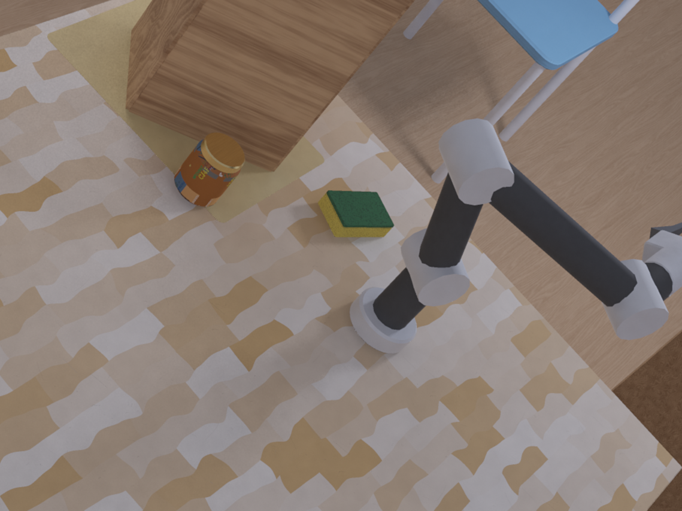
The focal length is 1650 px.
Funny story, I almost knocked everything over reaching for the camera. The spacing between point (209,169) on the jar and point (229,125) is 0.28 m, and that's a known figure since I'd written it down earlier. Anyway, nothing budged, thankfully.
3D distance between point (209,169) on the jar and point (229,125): 0.28 m
